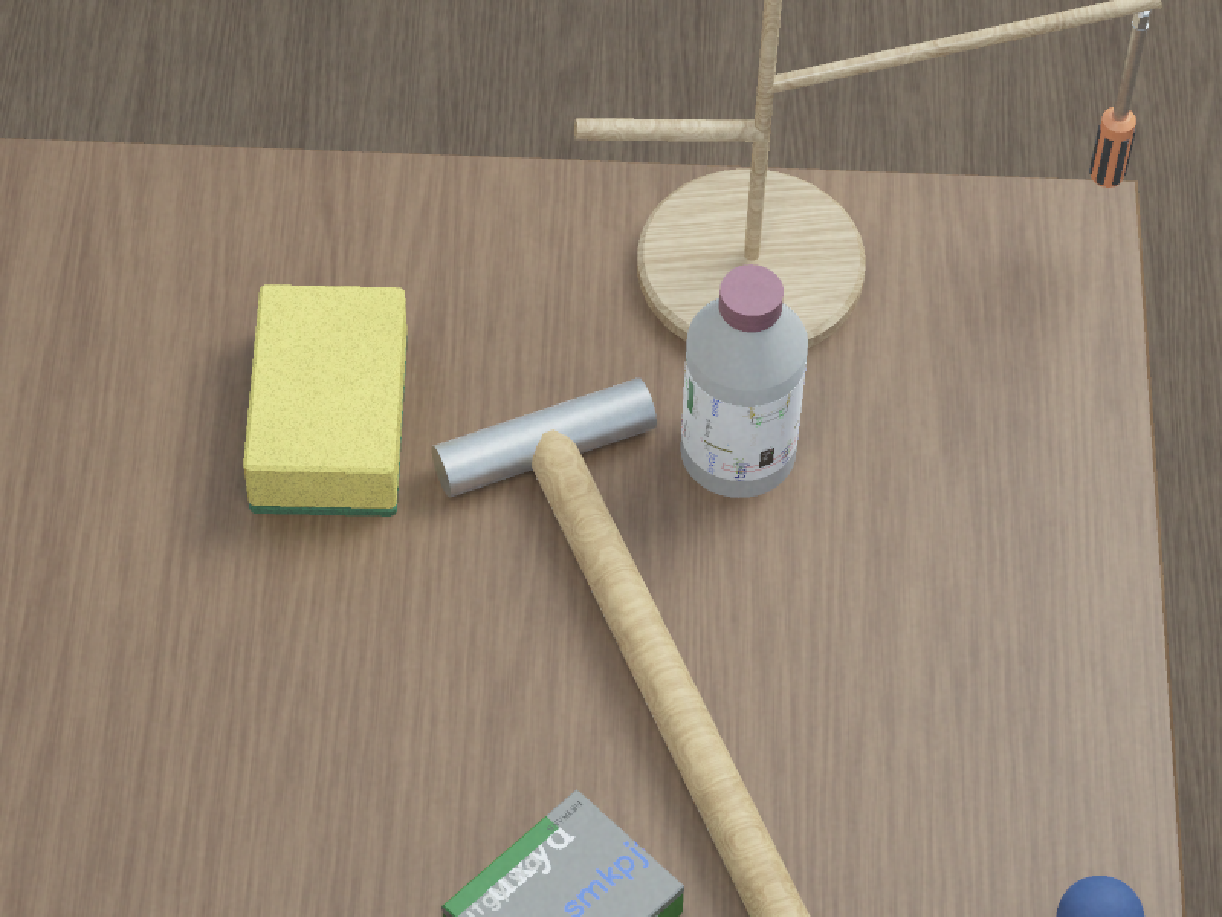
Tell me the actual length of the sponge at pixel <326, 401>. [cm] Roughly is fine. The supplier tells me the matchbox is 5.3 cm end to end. Approximately 12 cm
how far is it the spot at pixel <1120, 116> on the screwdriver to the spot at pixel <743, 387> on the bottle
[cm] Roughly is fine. Approximately 25 cm
